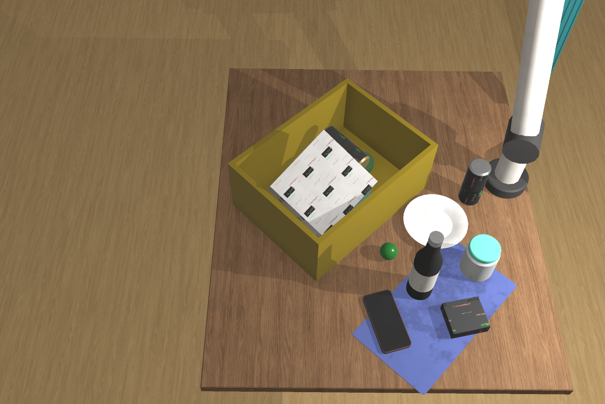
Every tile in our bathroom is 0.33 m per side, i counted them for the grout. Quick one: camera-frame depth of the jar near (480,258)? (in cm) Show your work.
Real span ≈ 11.4 cm
Edge pixels: (469, 279), (491, 236)
Span in pixels = sqrt((491 - 469)^2 + (279 - 236)^2) = 48 px
Focal length ≈ 670 px
Depth = focal length * real span / span in pixels = 670 * 11.4 / 48 = 159.1 cm
